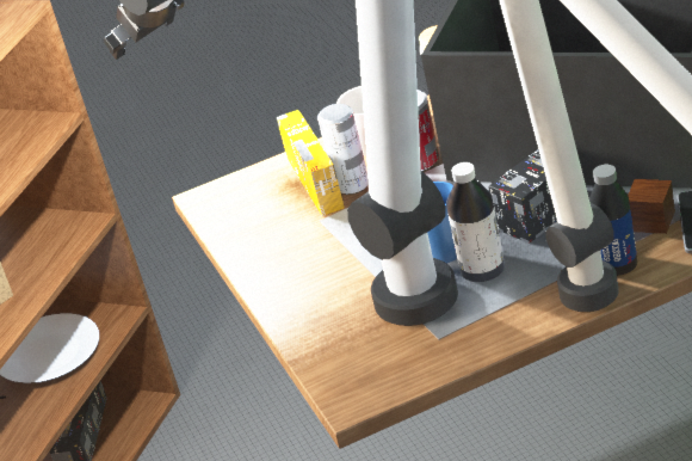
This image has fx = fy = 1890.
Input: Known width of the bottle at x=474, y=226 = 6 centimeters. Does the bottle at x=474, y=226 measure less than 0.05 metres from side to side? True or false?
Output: false
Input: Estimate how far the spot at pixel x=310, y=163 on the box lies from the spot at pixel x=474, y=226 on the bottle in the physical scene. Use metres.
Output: Straight line: 0.34 metres.
